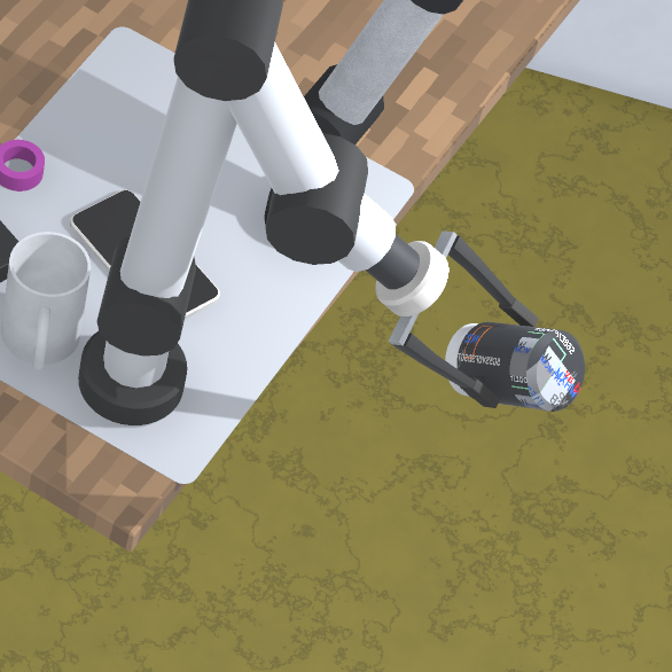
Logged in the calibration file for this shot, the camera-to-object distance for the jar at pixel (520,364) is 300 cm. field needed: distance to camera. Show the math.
Depth = 300.0 cm (as stated)
So the depth is 300.0 cm.
